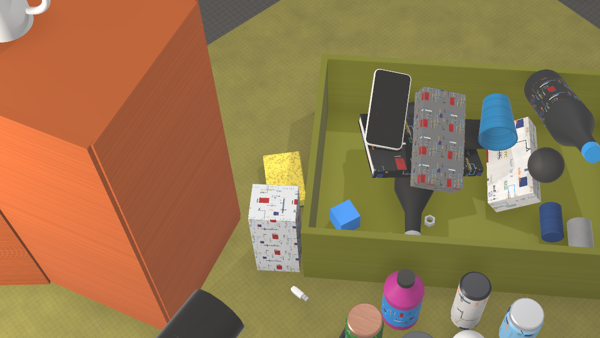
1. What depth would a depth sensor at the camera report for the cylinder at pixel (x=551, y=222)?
approximately 1.46 metres
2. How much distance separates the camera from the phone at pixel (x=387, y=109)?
approximately 1.48 metres
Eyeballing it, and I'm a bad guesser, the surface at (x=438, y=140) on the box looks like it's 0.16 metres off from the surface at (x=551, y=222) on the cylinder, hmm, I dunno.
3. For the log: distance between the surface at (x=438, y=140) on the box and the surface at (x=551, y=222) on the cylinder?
approximately 0.28 metres
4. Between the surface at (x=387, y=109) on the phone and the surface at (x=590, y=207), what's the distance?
approximately 0.45 metres
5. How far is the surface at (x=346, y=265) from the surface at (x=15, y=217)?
approximately 0.56 metres
